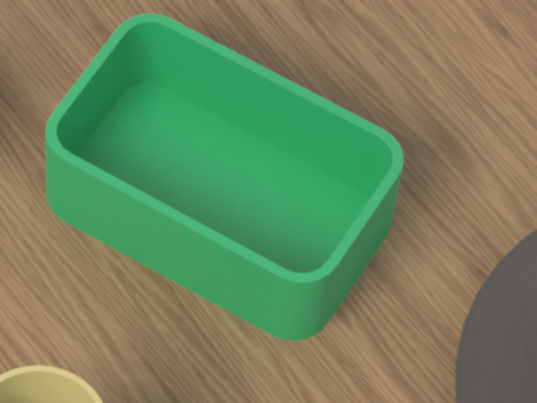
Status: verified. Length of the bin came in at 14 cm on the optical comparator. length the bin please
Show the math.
Actual size ≈ 14.0 cm, as given
There's nothing to calculate: the length is 14.0 cm.
